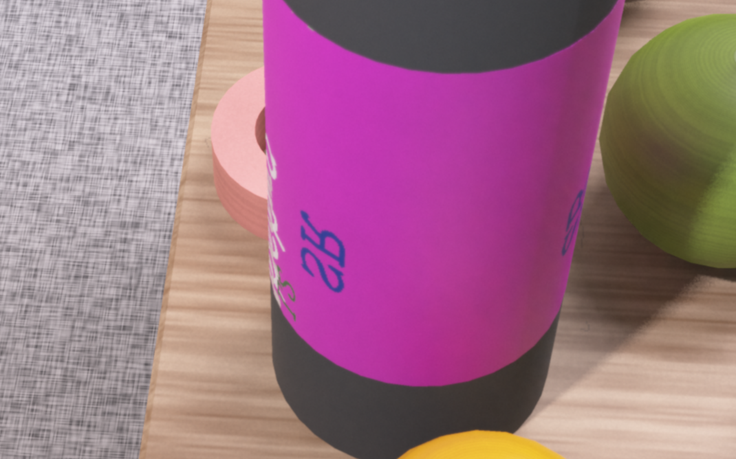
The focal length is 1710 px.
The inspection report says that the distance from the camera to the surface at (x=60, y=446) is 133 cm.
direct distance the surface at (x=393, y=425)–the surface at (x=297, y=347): 3 cm
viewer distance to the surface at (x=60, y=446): 133 cm
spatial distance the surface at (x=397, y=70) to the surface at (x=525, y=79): 3 cm
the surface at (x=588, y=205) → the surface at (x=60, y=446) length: 85 cm
